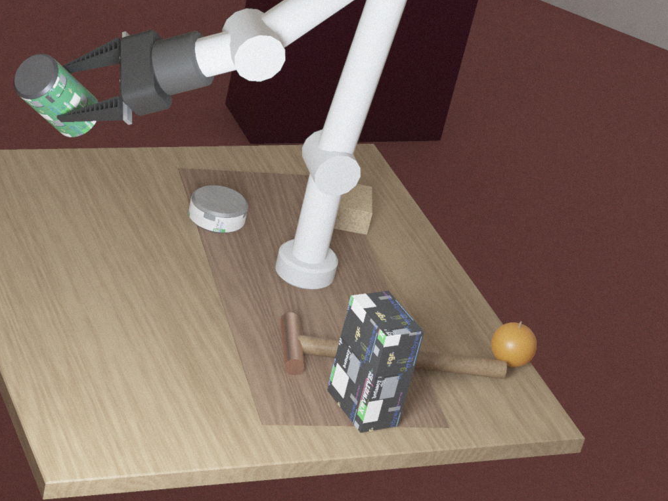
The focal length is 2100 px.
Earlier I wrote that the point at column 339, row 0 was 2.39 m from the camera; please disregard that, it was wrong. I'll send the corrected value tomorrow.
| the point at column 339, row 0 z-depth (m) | 2.7 |
